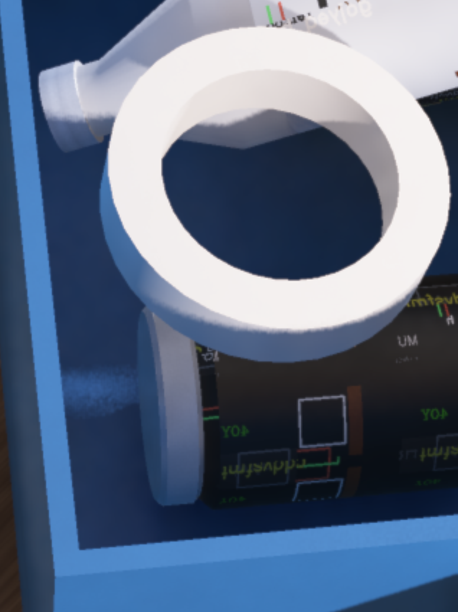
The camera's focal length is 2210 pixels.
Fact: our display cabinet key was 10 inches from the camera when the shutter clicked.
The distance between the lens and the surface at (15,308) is 27 inches.
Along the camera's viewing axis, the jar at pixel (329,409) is 30 inches out.
